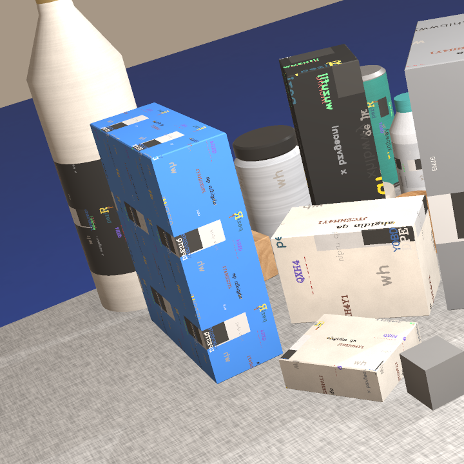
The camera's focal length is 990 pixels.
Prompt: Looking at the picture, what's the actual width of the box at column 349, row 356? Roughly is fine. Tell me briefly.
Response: Close to 4 inches.

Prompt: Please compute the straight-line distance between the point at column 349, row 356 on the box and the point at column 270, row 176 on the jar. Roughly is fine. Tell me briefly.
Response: Just about 11 inches.

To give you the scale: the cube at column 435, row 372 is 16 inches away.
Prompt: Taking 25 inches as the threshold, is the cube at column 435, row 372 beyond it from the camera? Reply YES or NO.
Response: NO

